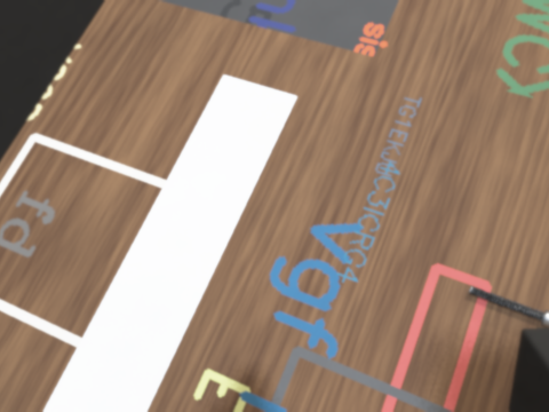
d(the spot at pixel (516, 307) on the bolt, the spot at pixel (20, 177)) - 23 cm
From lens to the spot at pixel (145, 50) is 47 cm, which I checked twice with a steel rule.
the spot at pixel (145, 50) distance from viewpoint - 47 cm
